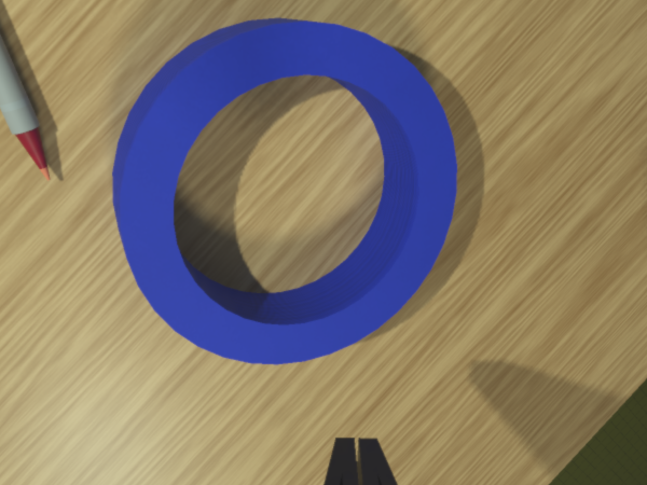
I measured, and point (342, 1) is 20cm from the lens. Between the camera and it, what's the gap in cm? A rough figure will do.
20cm.
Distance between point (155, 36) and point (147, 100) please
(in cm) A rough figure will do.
Approx. 2cm.
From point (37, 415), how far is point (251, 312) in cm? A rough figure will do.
Approx. 8cm.
